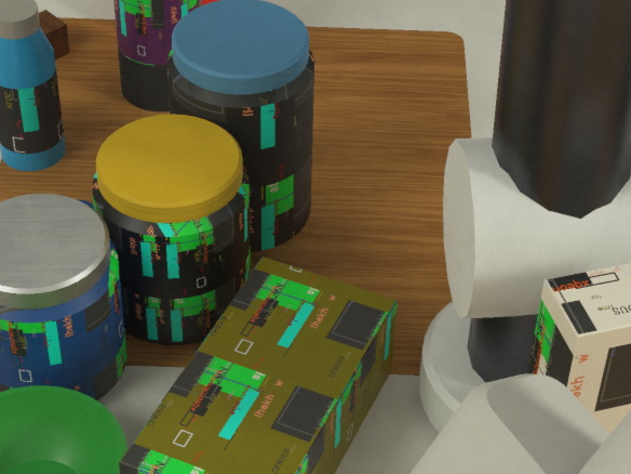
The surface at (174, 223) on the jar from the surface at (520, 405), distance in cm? Around 33 centimetres.
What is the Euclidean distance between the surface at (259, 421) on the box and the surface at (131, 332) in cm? ~15 centimetres
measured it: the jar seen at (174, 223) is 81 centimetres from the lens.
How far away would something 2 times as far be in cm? That comes to 162 centimetres.
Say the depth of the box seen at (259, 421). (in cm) It's 76 centimetres away.
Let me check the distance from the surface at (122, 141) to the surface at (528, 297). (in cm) It comes to 25 centimetres.
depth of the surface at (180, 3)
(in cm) It's 99 centimetres away.
